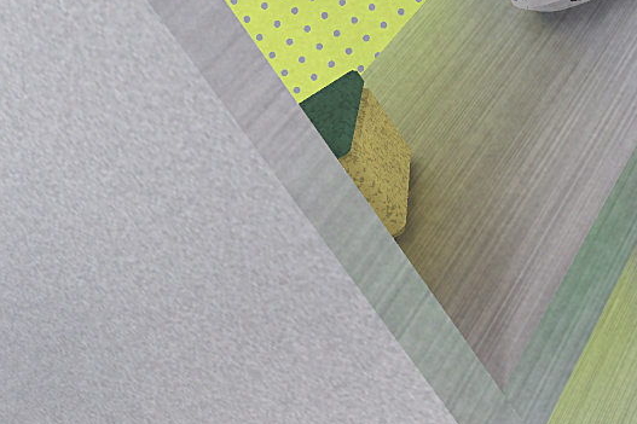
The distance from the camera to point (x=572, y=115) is 0.299 m.
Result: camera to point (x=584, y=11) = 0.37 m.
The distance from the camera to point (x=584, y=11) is 0.37 m.
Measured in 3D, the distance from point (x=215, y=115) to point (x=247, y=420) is 0.085 m.
